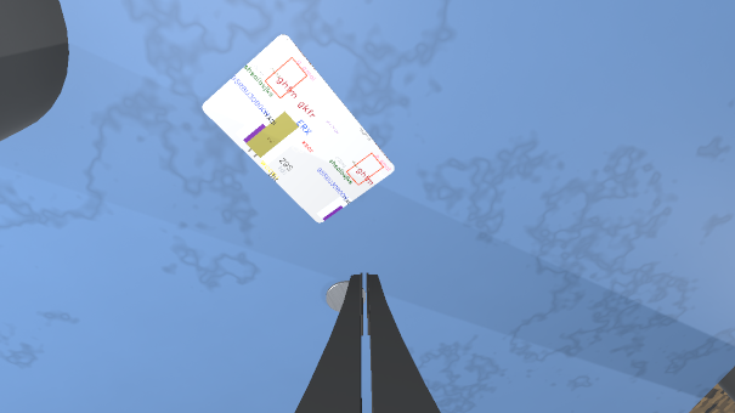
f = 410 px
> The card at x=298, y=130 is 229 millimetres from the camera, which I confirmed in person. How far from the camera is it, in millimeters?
It's 229 millimetres away.
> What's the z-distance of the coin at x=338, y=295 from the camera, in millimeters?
The depth is 291 millimetres.
